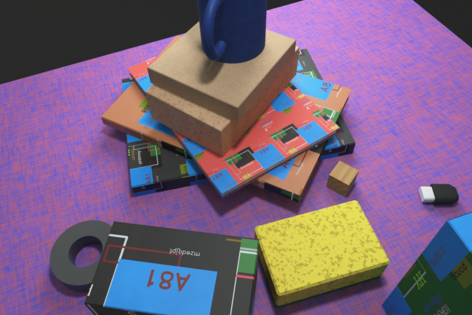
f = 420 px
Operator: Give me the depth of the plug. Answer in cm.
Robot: about 43.4 cm
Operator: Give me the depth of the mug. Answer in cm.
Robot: about 39.5 cm
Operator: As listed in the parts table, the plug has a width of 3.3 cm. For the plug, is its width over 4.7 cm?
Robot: no
